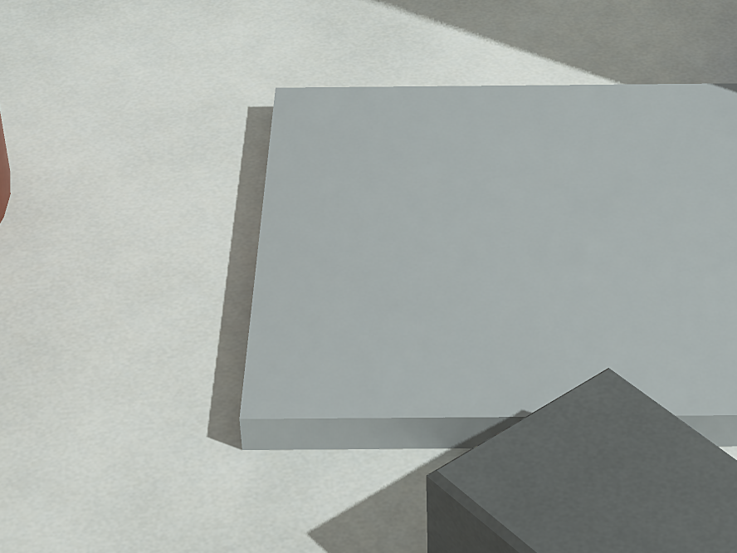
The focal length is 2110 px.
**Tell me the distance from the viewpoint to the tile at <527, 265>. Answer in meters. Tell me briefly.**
About 0.336m from the camera.

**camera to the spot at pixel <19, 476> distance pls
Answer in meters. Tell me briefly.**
0.311m or so.

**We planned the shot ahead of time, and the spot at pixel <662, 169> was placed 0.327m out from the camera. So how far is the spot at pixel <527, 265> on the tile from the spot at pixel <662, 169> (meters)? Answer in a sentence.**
It comes to 0.032m.

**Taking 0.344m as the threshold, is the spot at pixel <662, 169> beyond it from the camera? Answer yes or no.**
no

